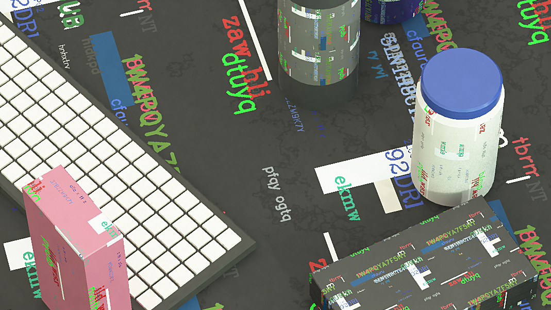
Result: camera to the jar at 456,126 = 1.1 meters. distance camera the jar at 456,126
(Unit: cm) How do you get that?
Distance from the camera: about 110.0 cm (given)
Answer: 110.0 cm
